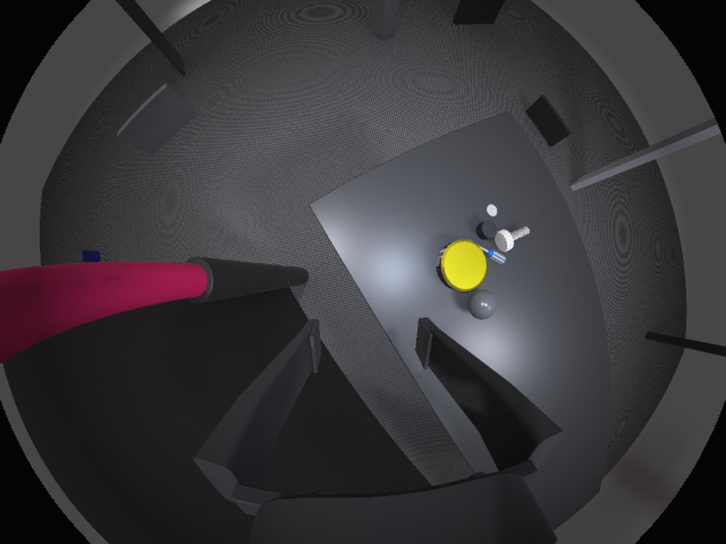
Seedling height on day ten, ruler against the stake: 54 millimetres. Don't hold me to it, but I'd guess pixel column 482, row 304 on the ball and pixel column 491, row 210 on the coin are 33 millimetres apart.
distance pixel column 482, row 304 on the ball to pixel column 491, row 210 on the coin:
183 millimetres
